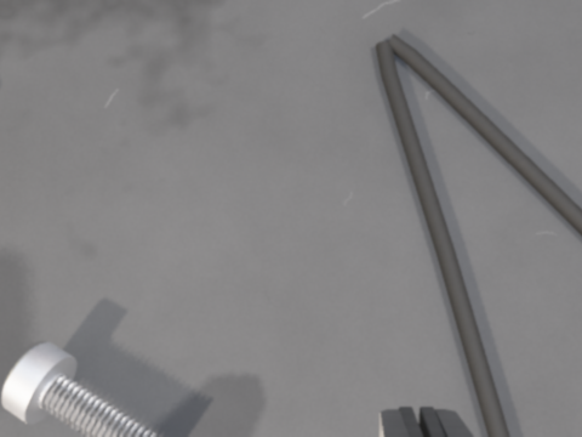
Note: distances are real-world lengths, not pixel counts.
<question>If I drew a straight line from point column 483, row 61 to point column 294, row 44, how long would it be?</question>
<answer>Close to 5.9 cm.</answer>
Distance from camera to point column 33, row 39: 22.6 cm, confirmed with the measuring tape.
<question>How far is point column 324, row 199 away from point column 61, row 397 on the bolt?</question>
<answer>It comes to 8.4 cm.</answer>
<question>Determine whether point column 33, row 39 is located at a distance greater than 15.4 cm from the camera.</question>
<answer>yes</answer>
